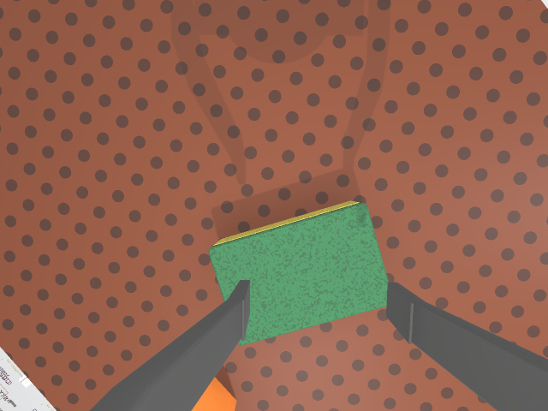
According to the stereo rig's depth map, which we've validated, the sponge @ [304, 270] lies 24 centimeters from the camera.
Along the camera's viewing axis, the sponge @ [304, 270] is 24 centimeters out.
